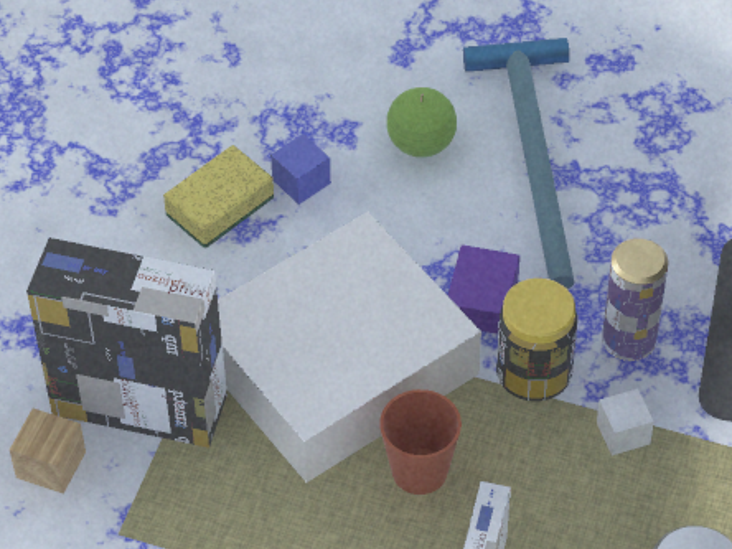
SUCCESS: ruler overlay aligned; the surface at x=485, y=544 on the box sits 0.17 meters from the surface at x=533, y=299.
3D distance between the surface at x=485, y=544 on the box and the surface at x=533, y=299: 0.17 meters
